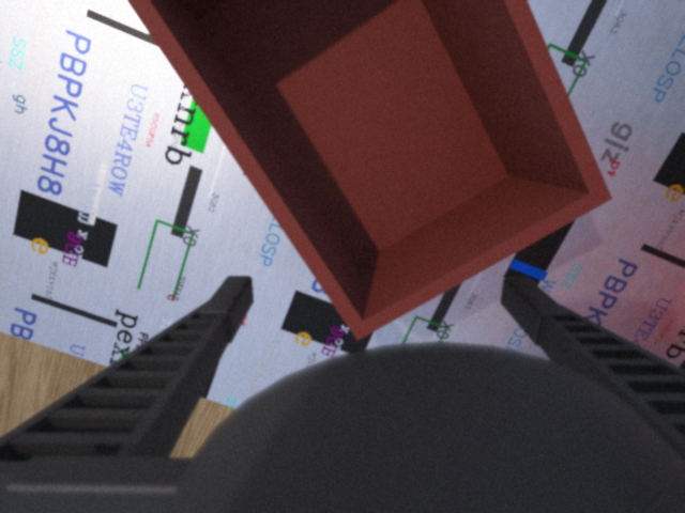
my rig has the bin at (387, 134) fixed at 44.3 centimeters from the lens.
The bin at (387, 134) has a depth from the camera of 44.3 centimeters.
